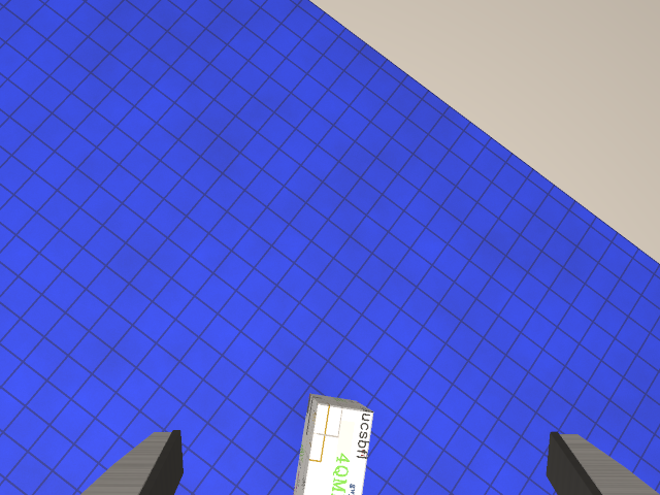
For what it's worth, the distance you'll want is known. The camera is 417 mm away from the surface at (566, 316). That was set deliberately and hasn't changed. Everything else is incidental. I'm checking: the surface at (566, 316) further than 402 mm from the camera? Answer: yes
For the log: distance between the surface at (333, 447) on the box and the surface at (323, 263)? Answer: 134 mm
